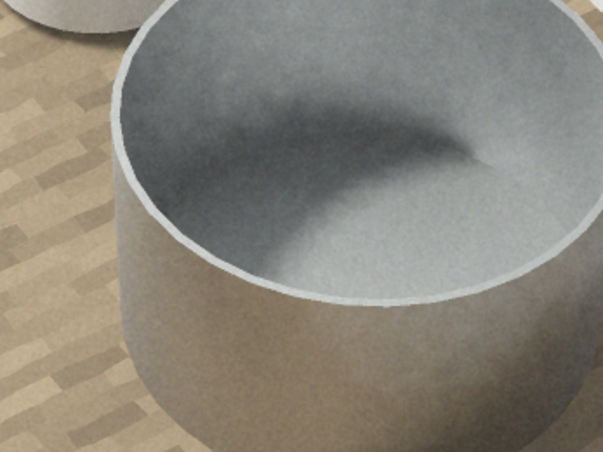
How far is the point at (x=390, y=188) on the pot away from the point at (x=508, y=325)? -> around 0.14 m
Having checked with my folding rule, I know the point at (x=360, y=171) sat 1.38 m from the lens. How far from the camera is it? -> 1.38 m
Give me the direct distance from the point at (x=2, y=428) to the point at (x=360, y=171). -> around 0.17 m
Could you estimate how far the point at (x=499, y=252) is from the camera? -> around 1.36 m
